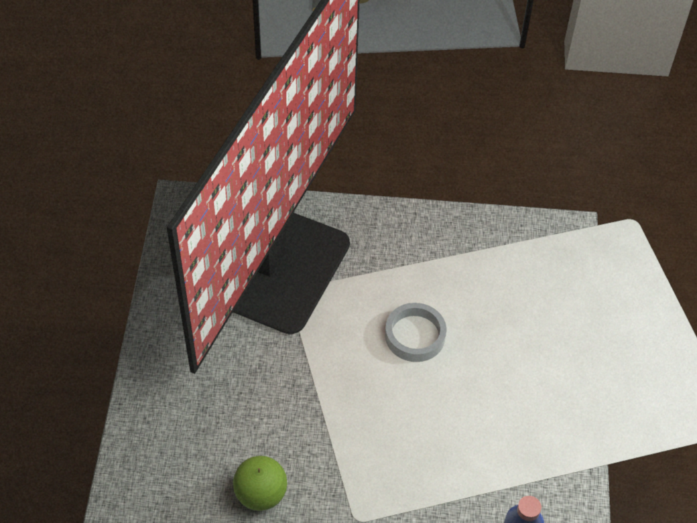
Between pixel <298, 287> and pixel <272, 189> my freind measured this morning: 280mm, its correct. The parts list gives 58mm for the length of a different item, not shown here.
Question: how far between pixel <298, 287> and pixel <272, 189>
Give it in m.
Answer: 0.28 m

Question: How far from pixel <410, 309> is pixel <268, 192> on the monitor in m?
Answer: 0.39 m

